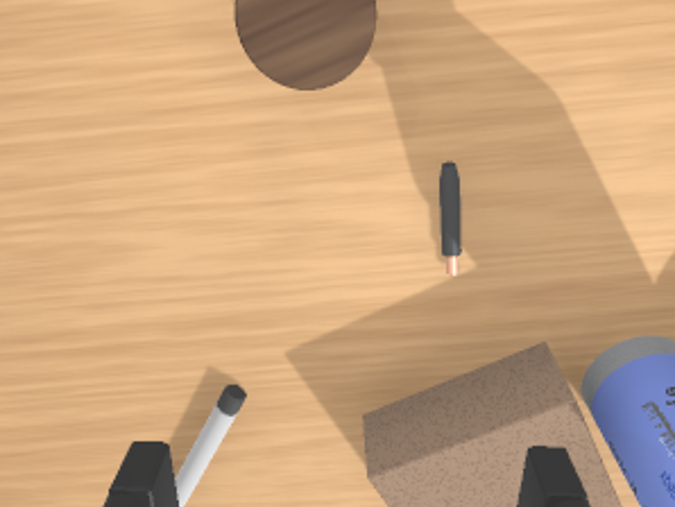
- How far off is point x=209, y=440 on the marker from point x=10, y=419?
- From point x=209, y=440 on the marker to point x=10, y=419 it is 109mm.
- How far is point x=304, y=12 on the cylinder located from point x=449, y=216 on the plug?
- Point x=304, y=12 on the cylinder and point x=449, y=216 on the plug are 109mm apart.
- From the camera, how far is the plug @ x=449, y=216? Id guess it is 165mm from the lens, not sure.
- The range from the camera to the plug @ x=449, y=216 is 259mm.
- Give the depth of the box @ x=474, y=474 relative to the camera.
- The depth of the box @ x=474, y=474 is 282mm.
